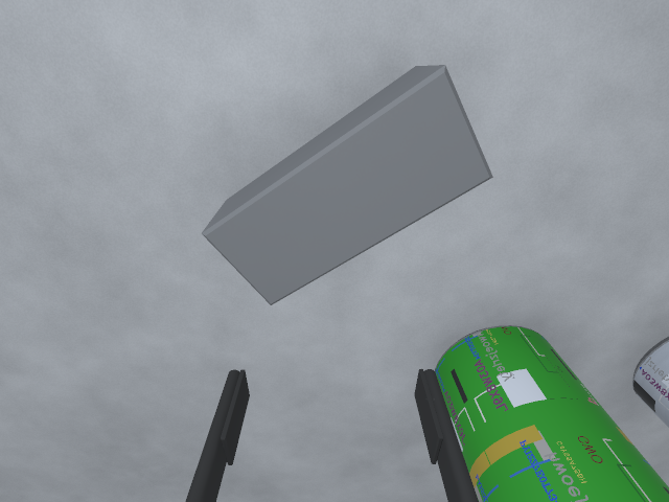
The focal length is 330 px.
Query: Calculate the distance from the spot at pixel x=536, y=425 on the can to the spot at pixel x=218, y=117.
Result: 18.7cm
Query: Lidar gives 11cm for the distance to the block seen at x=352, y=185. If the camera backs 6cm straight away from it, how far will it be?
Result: 17cm
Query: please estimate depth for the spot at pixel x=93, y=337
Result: 18.7cm
